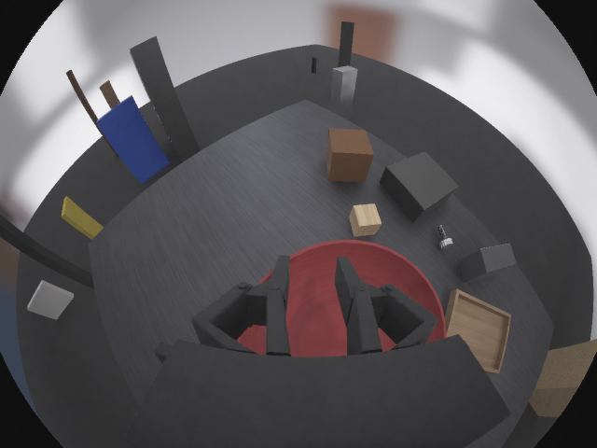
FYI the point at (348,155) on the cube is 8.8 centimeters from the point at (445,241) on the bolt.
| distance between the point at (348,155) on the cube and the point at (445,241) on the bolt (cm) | 8.8 |
